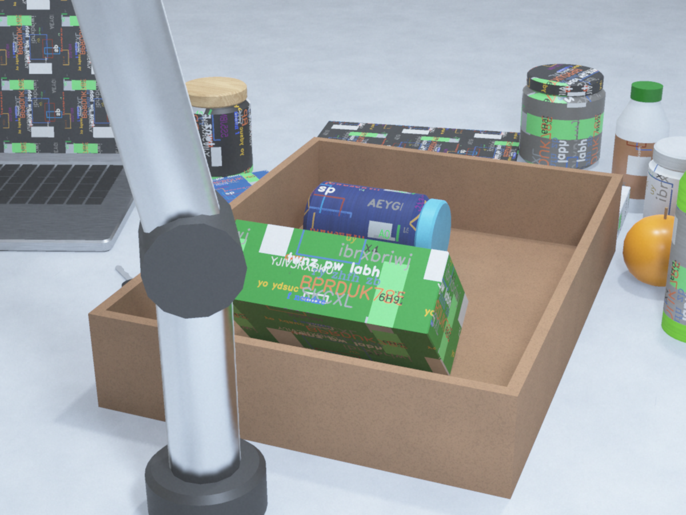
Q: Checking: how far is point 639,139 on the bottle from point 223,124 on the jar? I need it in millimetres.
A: approx 417 millimetres
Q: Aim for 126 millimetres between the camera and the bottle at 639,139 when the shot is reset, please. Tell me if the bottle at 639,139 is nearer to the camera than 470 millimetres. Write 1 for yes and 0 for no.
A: 0
